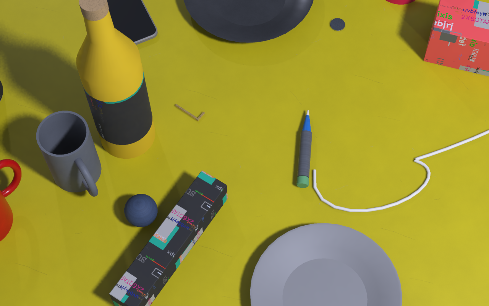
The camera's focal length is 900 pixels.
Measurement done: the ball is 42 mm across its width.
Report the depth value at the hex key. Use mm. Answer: 1260
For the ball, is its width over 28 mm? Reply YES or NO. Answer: YES
